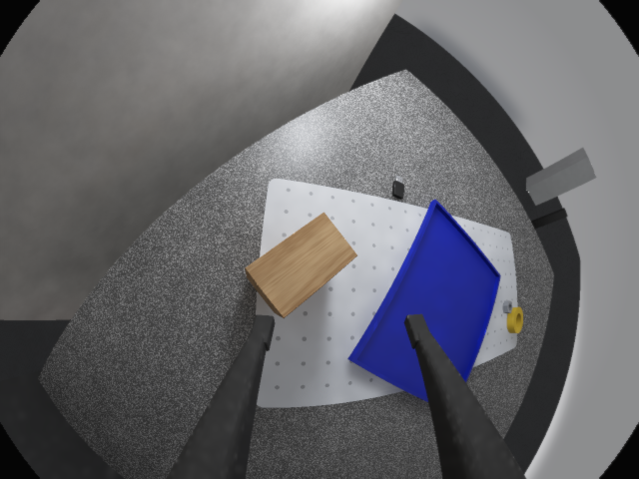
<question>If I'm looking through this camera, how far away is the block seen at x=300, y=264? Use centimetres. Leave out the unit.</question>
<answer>18.9</answer>
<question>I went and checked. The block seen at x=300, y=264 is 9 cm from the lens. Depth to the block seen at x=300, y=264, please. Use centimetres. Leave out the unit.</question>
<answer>9</answer>
